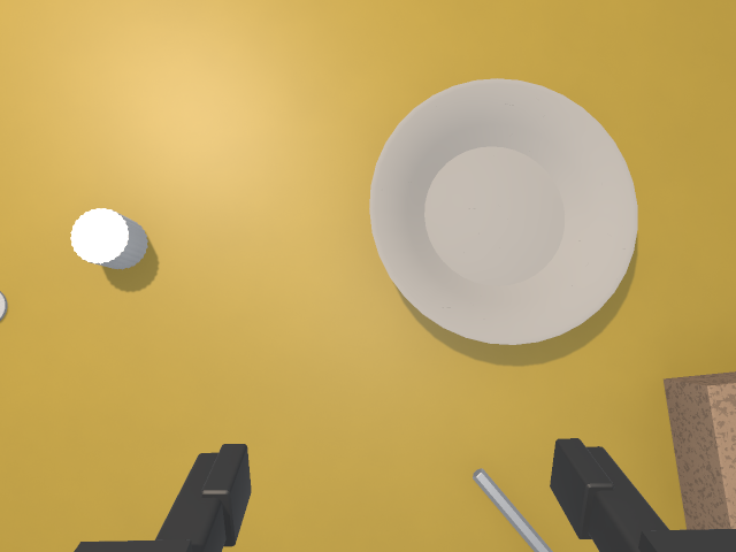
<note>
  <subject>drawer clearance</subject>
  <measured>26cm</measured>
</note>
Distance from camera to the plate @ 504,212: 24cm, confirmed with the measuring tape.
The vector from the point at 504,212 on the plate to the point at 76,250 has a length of 21cm.
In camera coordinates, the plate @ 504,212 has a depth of 24cm.
